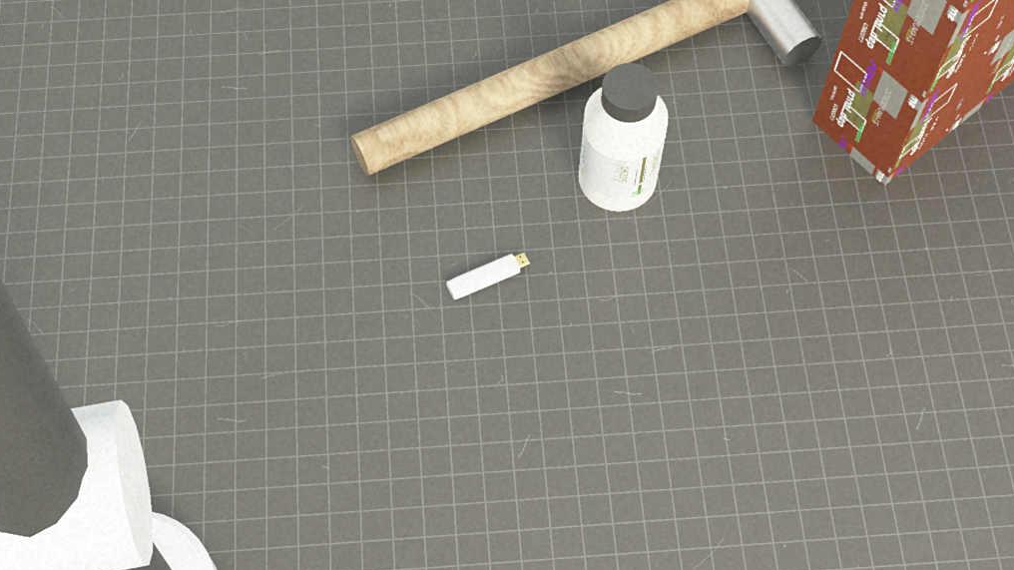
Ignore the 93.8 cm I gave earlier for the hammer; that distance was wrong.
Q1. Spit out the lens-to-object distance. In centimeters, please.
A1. 90.8 cm.

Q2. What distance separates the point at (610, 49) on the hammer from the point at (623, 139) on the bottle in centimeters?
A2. 10.6 cm.

